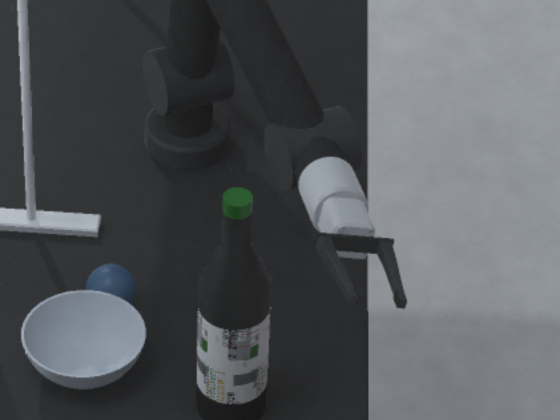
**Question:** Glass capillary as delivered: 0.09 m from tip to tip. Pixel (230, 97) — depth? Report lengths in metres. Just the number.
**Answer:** 2.94

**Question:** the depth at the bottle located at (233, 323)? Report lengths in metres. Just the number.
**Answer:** 2.54

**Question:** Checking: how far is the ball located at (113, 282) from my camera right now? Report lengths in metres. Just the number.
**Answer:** 2.73

